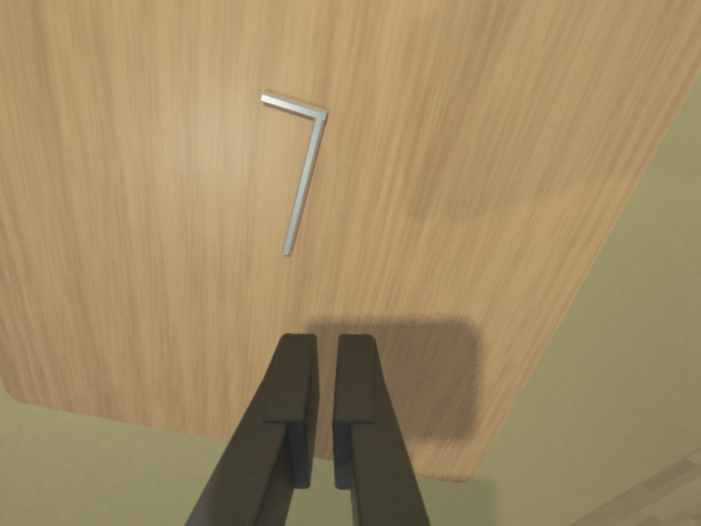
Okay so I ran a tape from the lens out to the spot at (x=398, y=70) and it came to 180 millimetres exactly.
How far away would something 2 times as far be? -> 360 millimetres
